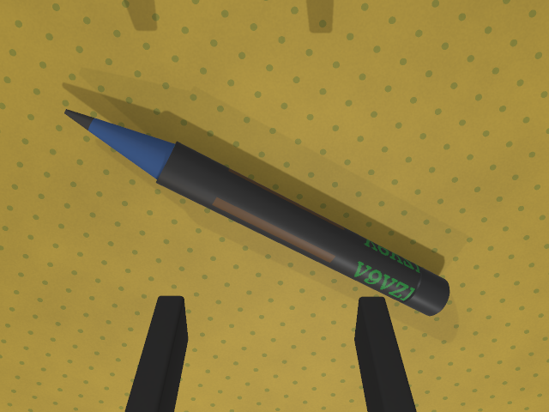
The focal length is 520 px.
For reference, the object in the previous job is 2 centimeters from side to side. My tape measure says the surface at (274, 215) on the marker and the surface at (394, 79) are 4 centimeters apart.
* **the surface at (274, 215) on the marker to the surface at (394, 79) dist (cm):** 4
